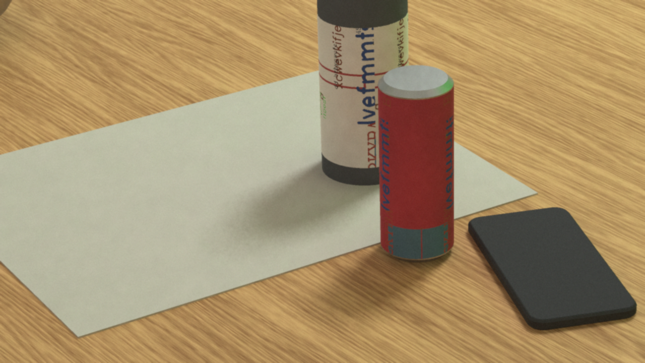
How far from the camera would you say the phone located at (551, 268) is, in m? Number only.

1.48

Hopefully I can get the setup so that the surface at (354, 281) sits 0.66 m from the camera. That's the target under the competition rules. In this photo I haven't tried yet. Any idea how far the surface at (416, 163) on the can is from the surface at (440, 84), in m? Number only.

0.06

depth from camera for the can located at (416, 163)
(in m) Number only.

1.47

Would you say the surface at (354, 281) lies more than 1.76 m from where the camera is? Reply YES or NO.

NO

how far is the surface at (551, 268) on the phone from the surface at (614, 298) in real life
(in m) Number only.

0.06

